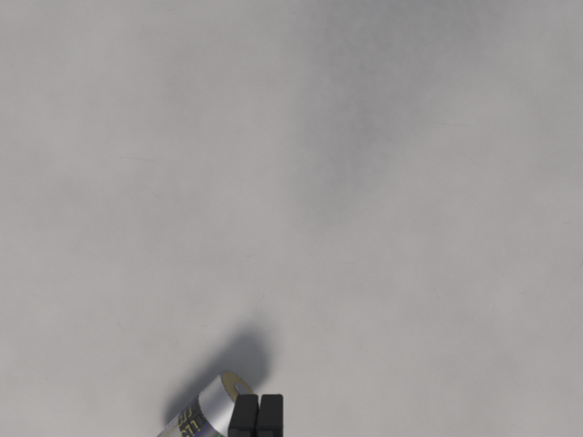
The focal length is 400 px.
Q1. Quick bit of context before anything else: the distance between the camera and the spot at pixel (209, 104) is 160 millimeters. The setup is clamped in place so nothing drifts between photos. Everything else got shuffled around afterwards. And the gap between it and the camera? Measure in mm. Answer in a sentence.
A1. The range from the camera to the spot at pixel (209, 104) is 160 millimeters.

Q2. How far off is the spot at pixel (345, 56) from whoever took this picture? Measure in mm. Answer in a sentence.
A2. Along the camera's viewing axis, the spot at pixel (345, 56) is 159 millimeters out.

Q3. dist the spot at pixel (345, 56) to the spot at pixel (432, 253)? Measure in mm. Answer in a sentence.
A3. As the crow flies, the spot at pixel (345, 56) to the spot at pixel (432, 253) is 86 millimeters.

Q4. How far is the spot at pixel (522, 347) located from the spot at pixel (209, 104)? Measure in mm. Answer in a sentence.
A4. Between the spot at pixel (522, 347) and the spot at pixel (209, 104), the distance is 158 millimeters.

